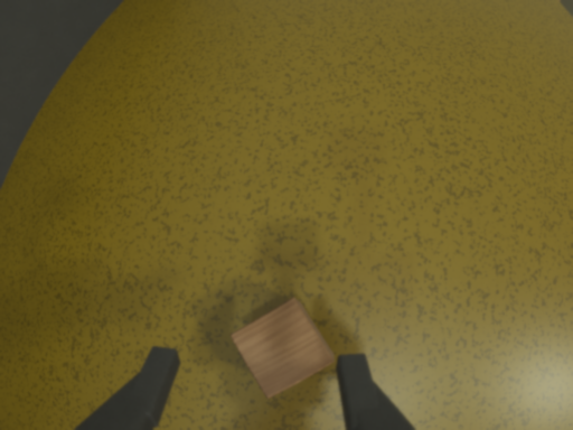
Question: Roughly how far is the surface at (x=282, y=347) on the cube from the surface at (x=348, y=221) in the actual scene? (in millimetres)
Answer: They're about 109 mm apart.

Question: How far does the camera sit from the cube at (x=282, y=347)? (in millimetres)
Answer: Somewhere near 153 mm.

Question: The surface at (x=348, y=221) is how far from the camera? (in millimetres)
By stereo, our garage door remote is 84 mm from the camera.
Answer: 220 mm, roughly.

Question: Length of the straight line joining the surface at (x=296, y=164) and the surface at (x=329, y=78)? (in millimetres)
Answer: Just about 109 mm.

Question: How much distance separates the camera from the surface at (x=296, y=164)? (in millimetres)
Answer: 246 mm.

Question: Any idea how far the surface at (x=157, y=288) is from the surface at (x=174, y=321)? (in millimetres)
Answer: Looks like 32 mm.

